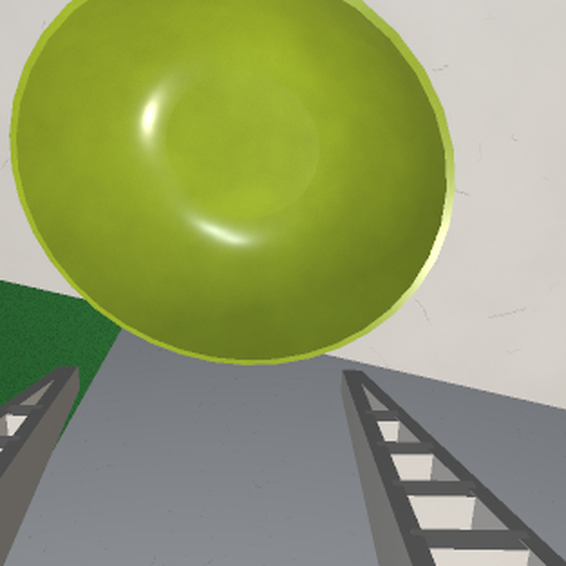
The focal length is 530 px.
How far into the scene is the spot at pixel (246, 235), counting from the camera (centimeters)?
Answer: 27.4
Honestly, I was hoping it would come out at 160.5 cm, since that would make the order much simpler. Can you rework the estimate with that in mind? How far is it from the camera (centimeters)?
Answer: 27.4
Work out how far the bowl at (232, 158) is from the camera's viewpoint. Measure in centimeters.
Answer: 25.1
